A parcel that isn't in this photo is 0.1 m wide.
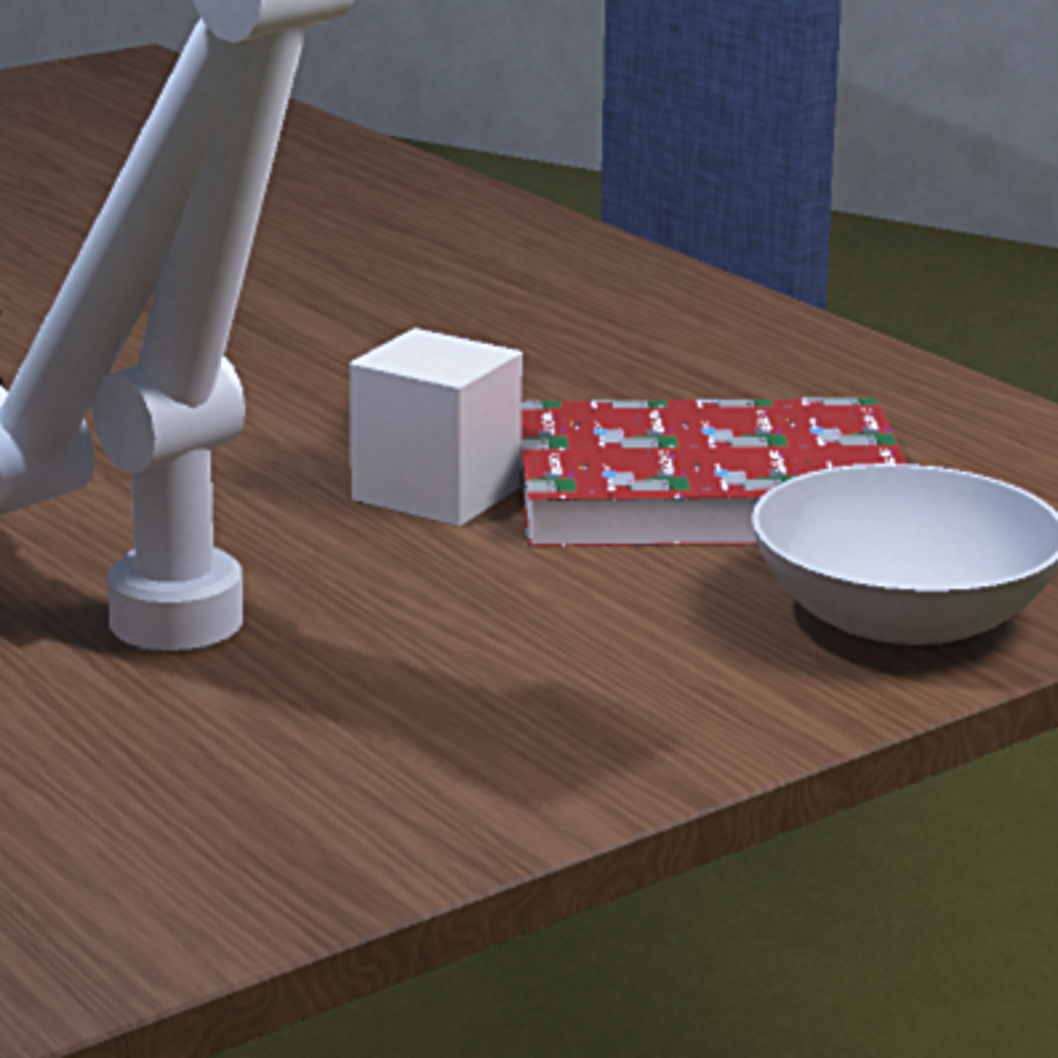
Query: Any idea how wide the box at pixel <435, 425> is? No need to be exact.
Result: around 0.1 m
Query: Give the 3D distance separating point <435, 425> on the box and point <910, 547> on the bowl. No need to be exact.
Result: around 0.3 m
